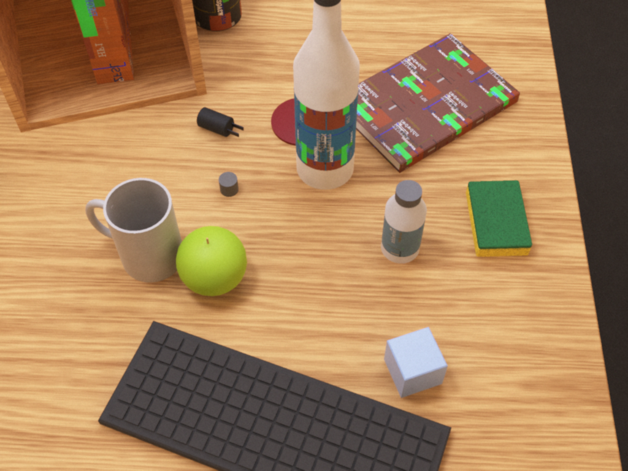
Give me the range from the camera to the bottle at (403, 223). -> 0.947 meters
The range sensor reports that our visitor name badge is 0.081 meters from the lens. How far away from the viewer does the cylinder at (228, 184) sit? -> 1.057 meters
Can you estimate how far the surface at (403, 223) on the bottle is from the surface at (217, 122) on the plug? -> 0.315 meters
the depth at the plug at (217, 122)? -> 1.11 meters
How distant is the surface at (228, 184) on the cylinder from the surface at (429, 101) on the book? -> 0.304 meters
